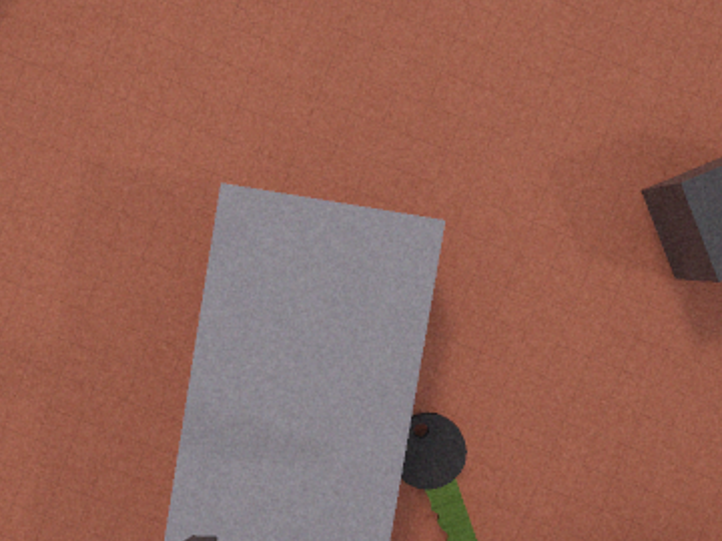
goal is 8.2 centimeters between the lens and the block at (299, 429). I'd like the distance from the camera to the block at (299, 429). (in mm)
200
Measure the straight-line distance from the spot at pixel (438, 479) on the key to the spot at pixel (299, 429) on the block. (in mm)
53
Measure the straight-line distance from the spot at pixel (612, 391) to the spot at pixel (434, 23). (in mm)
108
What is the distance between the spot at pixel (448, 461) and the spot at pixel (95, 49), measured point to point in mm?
142
